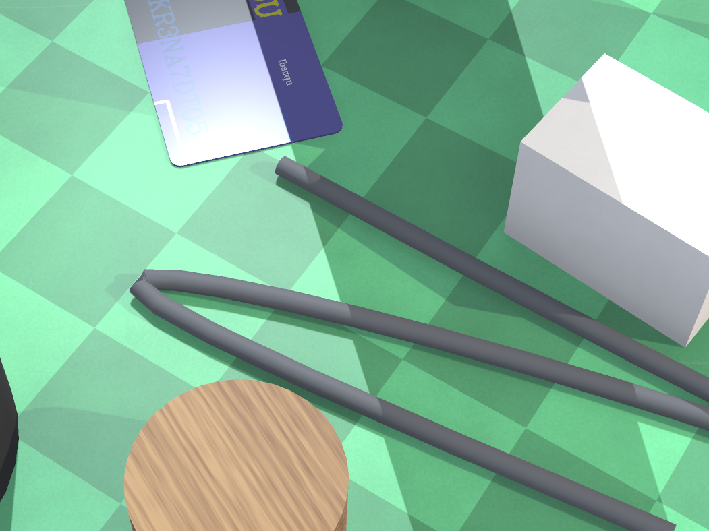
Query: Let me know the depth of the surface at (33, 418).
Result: ~15.8 inches.
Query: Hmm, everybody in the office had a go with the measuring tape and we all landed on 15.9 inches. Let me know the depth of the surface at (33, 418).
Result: 15.9 inches.
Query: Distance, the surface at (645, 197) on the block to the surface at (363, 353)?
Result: ~3.5 inches.
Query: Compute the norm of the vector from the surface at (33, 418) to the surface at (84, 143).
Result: ~3.7 inches.
